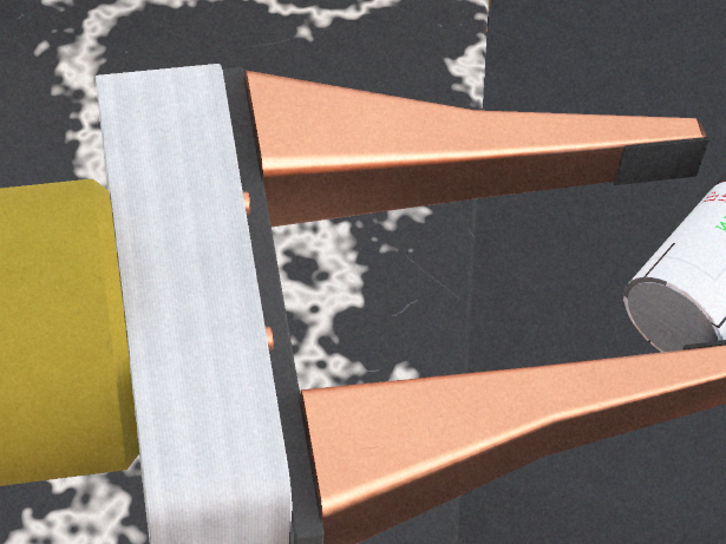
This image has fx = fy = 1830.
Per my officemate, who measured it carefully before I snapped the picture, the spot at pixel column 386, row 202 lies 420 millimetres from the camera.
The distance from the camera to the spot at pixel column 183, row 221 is 383 millimetres.
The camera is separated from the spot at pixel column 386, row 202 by 420 millimetres.
